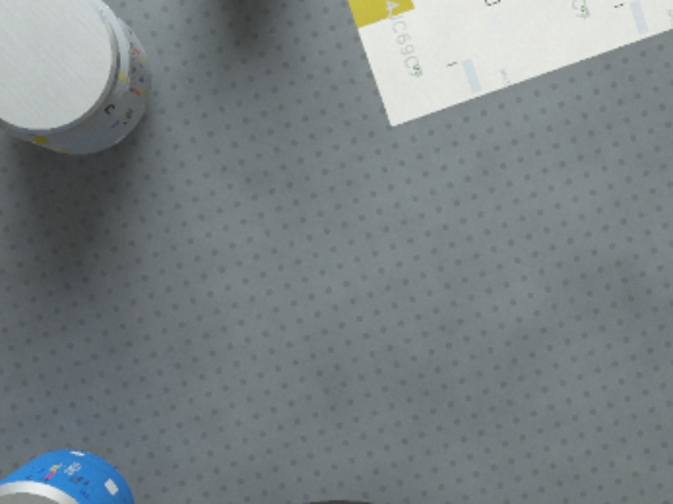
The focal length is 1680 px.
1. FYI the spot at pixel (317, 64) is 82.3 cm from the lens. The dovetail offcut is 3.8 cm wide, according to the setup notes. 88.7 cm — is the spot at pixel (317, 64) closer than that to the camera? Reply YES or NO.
YES
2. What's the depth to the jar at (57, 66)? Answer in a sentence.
It's 71.5 cm away.
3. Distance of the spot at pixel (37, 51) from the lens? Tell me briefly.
71.5 cm from the camera.
